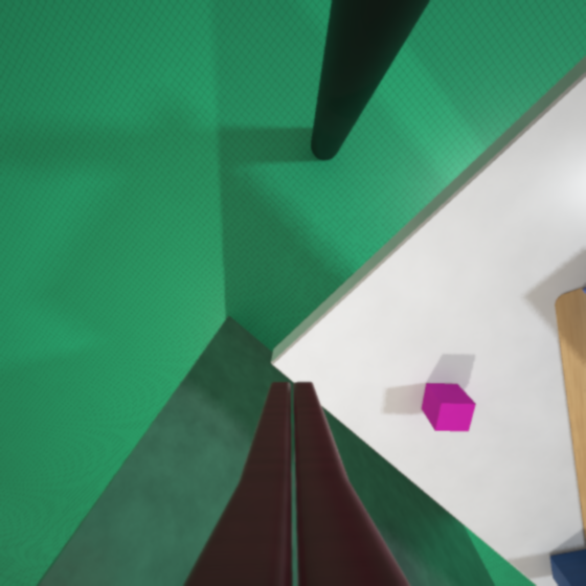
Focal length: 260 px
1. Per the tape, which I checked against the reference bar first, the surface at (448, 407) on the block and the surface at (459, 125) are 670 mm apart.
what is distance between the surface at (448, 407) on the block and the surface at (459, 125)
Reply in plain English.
The answer is 670 mm.
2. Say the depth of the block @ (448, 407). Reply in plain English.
The depth is 156 mm.
